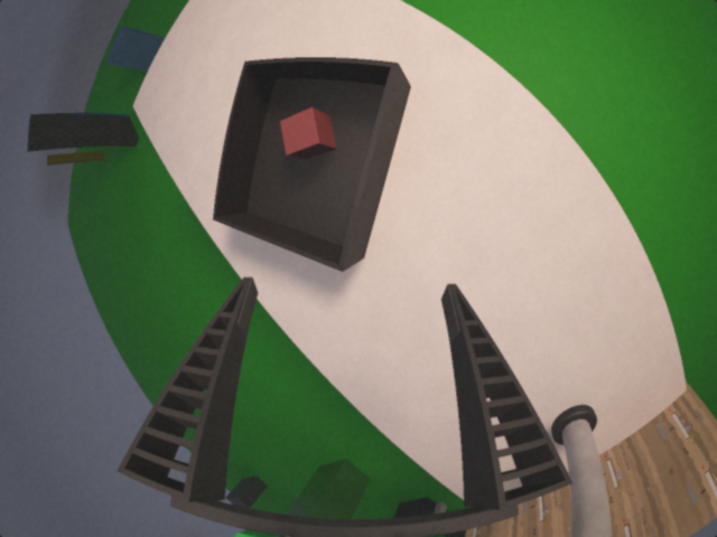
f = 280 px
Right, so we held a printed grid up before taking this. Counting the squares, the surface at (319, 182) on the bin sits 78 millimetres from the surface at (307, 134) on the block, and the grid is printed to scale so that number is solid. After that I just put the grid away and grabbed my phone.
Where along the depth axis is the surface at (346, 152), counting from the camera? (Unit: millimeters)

around 348 millimetres

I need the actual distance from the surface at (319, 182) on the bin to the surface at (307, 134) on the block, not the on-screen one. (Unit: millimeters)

78 millimetres

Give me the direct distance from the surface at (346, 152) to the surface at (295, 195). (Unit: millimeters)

around 100 millimetres

